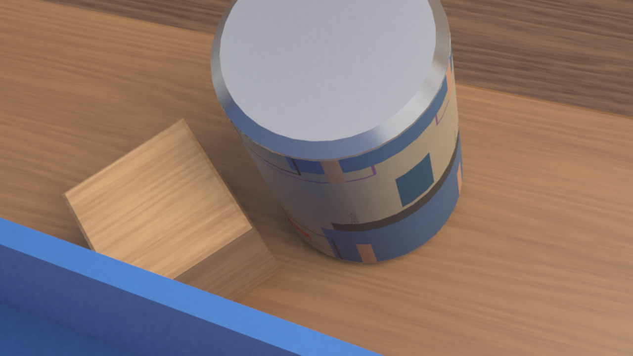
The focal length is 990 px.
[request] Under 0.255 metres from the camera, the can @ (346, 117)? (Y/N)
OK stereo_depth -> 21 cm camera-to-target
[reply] Y
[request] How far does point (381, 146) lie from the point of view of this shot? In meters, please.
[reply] Point (381, 146) is at a depth of 0.21 metres.
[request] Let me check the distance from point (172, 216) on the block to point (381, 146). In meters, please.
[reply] The segment joining point (172, 216) on the block and point (381, 146) has a length of 0.07 metres.
